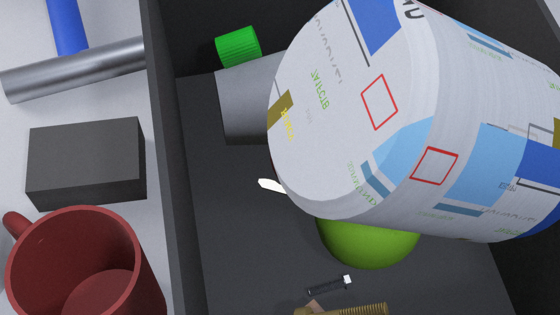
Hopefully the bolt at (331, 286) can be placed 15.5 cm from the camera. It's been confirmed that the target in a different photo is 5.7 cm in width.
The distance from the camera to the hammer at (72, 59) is 48.9 cm.
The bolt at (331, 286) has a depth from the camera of 41 cm.
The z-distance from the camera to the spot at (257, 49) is 42.5 cm.
